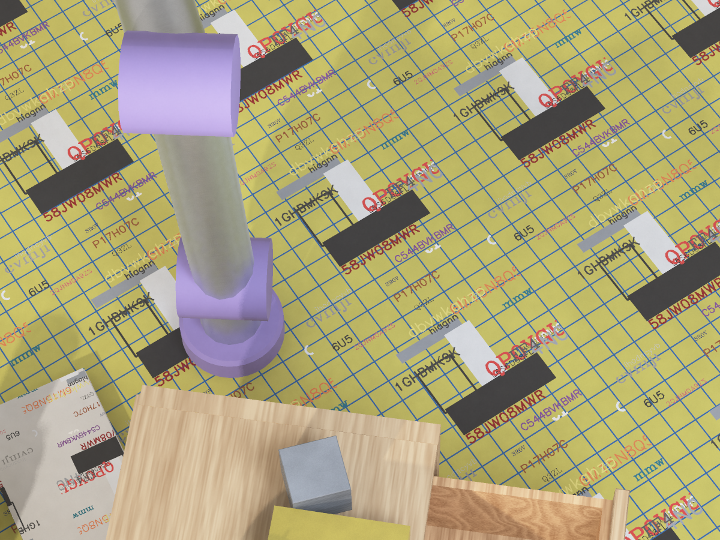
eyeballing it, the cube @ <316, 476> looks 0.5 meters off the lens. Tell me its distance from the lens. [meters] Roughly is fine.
1.8 meters
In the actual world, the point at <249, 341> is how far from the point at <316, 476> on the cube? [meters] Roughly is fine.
0.4 meters
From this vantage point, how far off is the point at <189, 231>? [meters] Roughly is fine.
2 meters
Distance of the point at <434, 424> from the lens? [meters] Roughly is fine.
1.9 meters
